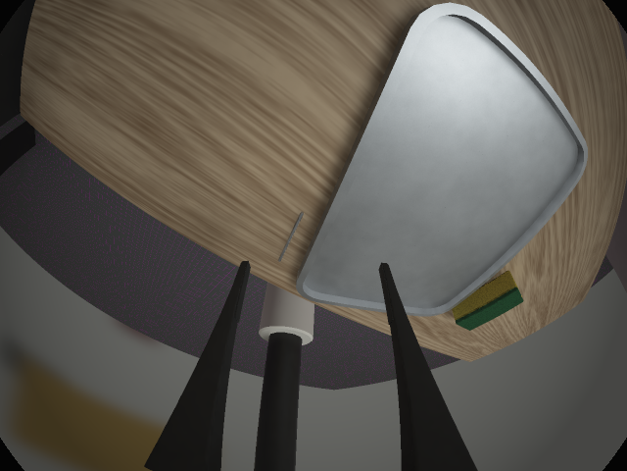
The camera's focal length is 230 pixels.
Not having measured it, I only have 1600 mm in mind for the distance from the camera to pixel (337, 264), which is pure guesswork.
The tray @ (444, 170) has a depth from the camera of 152 mm.
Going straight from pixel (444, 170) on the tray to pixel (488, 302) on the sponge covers 226 mm.
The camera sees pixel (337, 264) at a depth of 234 mm.
